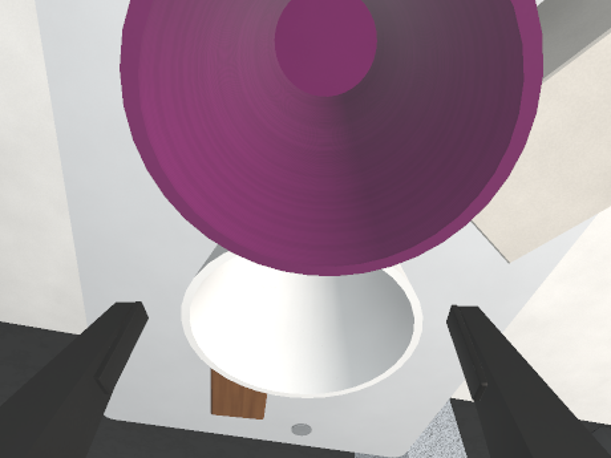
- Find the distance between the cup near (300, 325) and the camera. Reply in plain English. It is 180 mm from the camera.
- The z-distance from the camera to the cup near (300, 325) is 180 mm.
